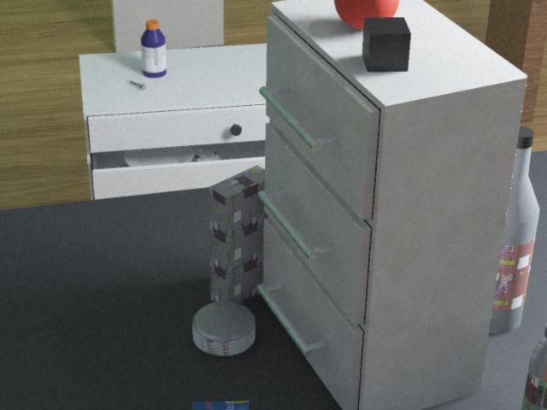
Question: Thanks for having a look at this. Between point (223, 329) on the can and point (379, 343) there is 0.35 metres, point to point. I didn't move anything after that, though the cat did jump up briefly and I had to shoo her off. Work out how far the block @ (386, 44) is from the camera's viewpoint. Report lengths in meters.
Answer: 1.68 m

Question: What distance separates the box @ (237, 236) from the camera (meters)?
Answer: 2.13 m

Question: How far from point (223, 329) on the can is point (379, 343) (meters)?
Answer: 0.35 m

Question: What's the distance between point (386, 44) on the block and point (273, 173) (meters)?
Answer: 0.43 m

